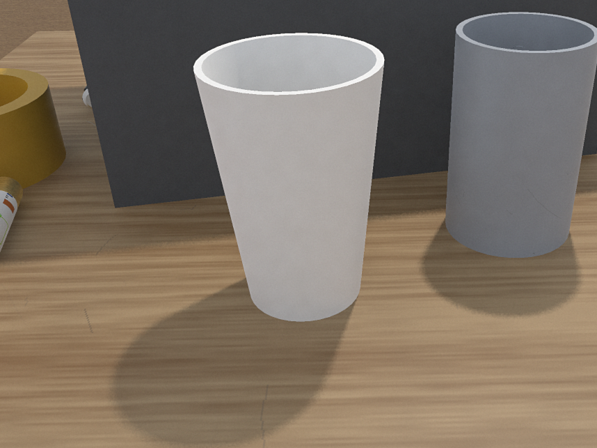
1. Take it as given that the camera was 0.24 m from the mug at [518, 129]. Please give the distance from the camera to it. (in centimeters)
24
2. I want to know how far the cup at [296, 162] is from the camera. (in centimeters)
19.9
